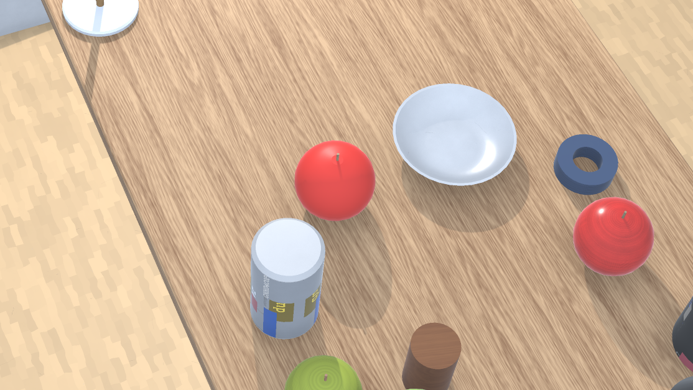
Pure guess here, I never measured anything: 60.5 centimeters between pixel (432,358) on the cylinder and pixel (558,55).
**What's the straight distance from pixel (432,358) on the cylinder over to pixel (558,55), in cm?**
roughly 45.3 cm

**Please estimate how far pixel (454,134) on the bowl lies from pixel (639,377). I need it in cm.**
roughly 32.2 cm

